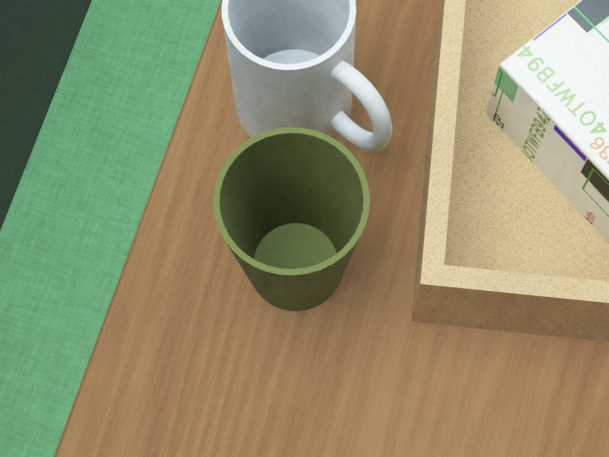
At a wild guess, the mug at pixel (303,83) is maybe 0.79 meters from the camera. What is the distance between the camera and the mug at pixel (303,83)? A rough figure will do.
0.69 meters.
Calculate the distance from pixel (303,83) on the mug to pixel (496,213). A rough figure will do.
0.14 meters.
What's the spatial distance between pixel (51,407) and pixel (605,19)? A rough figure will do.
0.89 meters.
